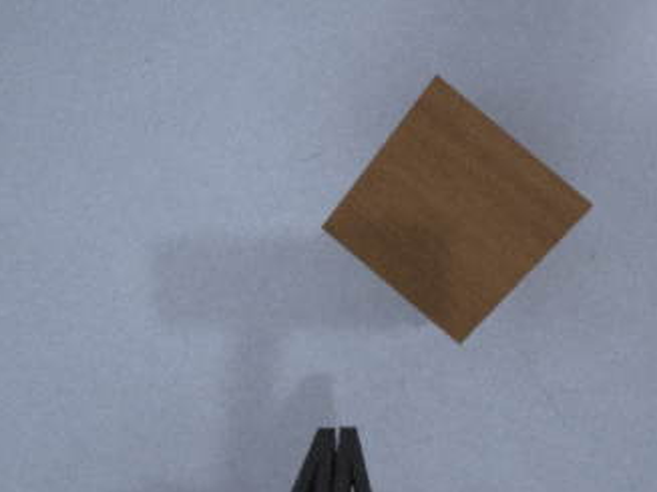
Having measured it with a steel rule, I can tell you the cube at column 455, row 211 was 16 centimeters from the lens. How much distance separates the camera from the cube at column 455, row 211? 16 centimeters
